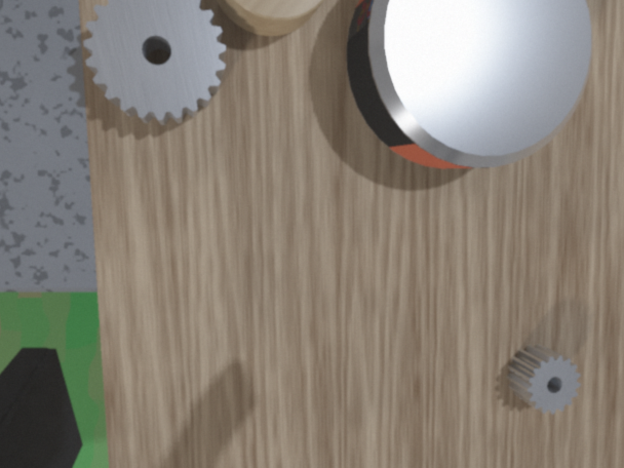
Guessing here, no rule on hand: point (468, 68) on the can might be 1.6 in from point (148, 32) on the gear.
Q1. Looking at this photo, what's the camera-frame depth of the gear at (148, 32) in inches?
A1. Around 6.6 in.

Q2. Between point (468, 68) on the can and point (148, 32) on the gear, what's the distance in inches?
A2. Straight line: 4.2 in.

